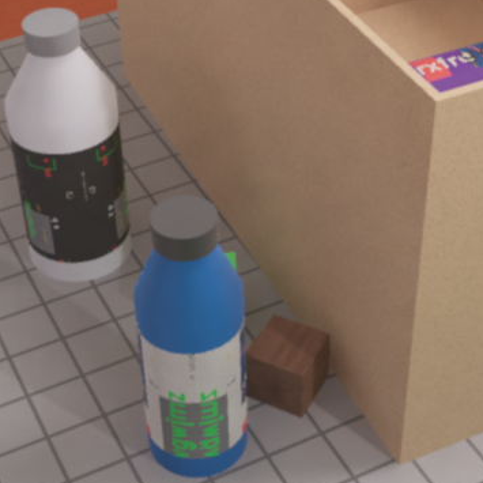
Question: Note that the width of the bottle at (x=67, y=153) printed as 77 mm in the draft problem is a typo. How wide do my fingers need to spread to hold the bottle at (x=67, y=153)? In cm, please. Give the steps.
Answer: Depth ≈ 65.5 cm
Edges: (12, 153), (119, 135)
Size in pixels = √((119 - 12)² + (153 - 135)²) = 109 px
Focal length ≈ 1170 px
Actual size = depth × size in pixels / focal length = 65.5 × 109 / 1170 = 6.1 cm
